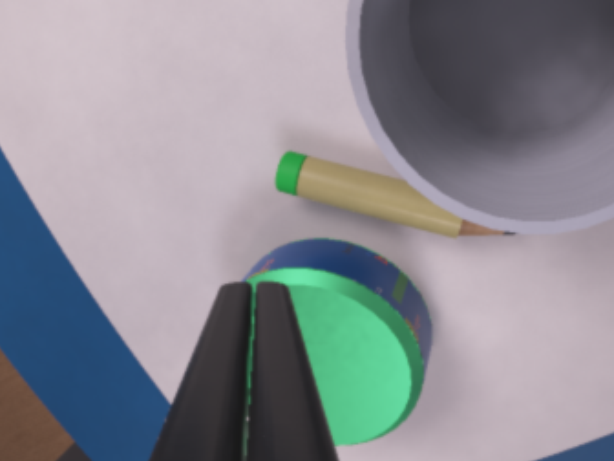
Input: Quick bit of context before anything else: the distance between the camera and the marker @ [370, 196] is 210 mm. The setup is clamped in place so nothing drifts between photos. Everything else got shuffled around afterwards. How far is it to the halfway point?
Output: 105 mm
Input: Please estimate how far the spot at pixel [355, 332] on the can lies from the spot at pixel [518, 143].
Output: 88 mm
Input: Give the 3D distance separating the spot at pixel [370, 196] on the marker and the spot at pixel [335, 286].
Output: 35 mm
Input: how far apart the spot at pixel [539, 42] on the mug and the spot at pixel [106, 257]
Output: 224 mm
